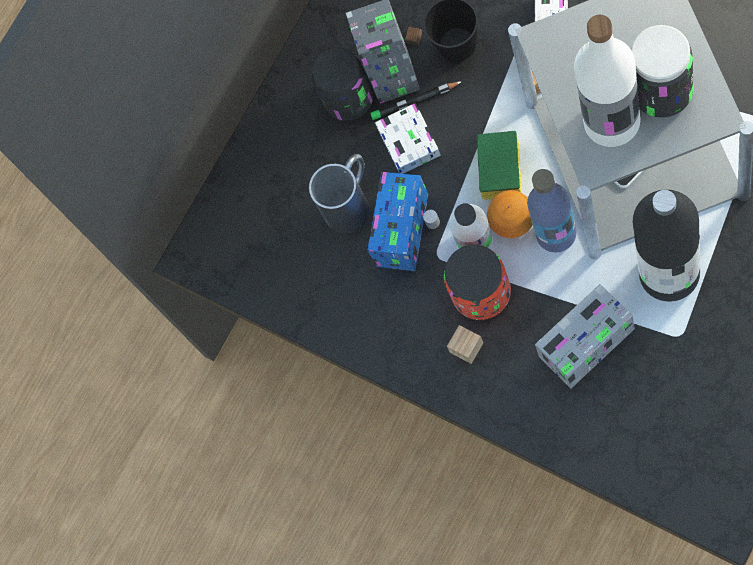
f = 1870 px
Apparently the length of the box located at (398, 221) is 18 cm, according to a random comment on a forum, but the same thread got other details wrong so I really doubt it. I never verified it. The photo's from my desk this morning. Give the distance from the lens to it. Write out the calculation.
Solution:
True size ≈ 14.0 cm
Endpoints: (390, 267), (406, 174)
Size in the image = √((406 − 390)² + (267 − 174)²) = 94 px
Distance from the camera = focal length × true size / size in the image = 1870 × 14.0 / 94 = 278.5 cm
